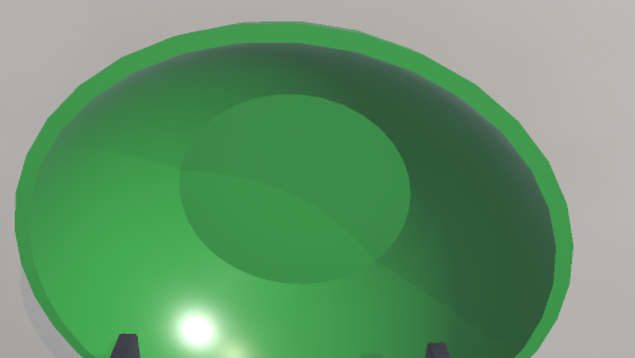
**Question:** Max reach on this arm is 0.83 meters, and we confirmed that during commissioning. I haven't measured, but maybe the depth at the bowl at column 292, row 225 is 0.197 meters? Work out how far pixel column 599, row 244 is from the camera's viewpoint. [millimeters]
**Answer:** Around 150 mm

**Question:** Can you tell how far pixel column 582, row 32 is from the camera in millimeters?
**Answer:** Around 119 mm

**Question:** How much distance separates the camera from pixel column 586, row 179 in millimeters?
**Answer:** Around 139 mm

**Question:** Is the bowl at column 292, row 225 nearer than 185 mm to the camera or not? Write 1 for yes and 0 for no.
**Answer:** 1

